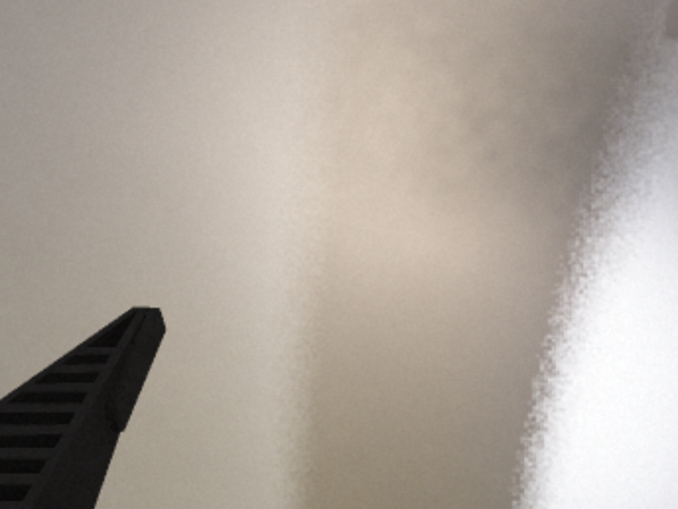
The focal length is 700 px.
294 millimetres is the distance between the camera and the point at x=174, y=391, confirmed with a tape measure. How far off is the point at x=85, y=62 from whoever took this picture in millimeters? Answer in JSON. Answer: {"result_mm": 243}
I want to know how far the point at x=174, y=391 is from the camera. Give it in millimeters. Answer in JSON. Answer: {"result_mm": 294}
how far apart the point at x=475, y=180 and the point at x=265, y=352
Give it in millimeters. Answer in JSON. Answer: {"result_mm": 107}
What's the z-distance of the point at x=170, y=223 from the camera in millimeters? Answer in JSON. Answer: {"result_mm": 260}
